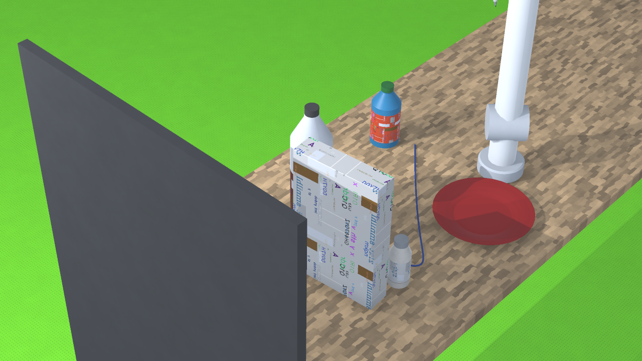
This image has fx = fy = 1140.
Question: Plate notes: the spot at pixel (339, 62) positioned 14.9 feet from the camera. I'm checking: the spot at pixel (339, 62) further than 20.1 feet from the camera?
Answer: No

